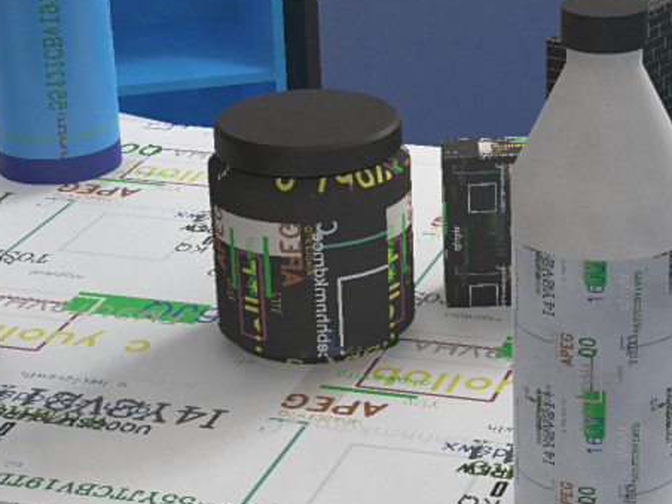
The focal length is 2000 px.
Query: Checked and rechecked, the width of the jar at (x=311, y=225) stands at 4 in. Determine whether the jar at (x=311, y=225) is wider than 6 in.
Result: nope
